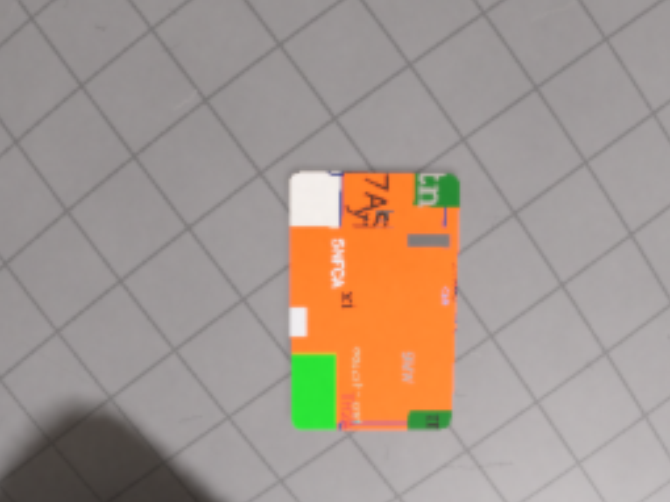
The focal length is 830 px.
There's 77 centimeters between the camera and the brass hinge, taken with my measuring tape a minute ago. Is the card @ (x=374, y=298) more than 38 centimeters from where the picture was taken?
no

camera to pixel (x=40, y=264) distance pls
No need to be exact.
roughly 27 centimeters

